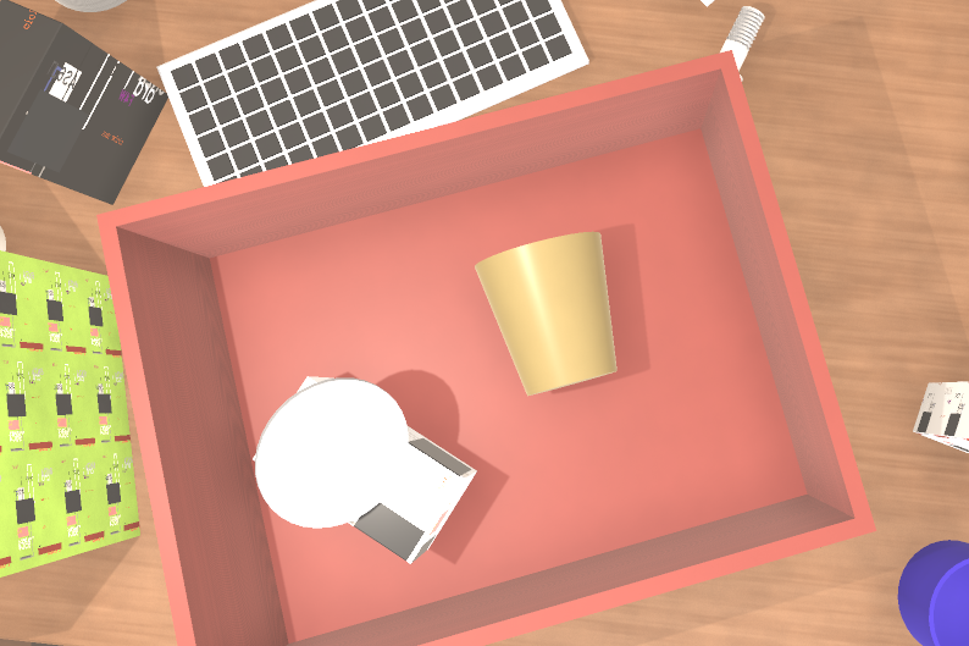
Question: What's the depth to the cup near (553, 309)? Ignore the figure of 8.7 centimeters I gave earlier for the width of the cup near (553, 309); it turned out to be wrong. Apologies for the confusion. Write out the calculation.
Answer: Actual span: about 7.7 cm
Opposite edges: (499, 328), (608, 298)
Span in the image = sqrt((608 - 499)^2 + (328 - 298)^2) = 113 px
Focal length: about 1160 px
Distance from the camera = focal length * actual span / span in the image = 1160 * 7.7 / 113 = 79.0 cm
